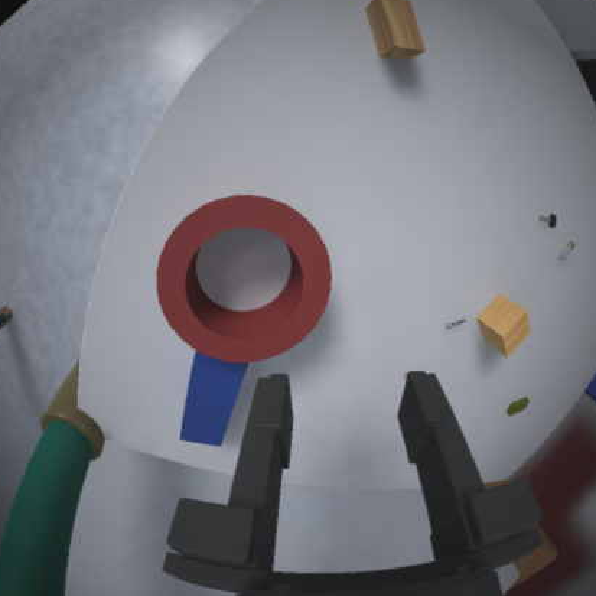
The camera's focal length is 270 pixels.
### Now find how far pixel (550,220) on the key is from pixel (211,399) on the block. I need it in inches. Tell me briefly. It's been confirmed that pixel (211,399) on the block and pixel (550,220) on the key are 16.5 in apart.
I get 16.5 in.

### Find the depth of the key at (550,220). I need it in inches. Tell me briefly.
The camera is 9 in from the key at (550,220).

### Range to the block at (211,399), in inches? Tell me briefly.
7.6 in.

